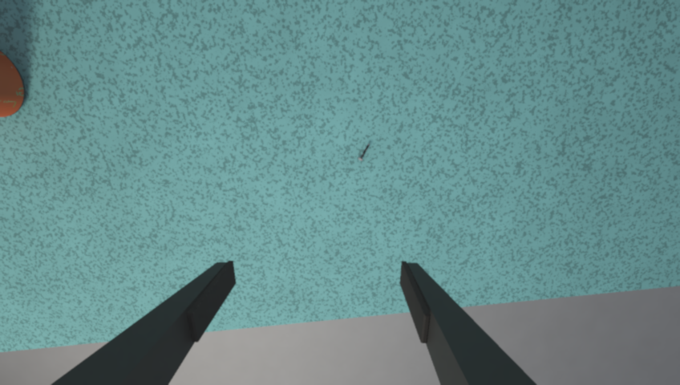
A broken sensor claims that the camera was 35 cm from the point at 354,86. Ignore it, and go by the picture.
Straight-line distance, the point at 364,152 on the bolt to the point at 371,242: 12 cm.
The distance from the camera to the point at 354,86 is 27 cm.
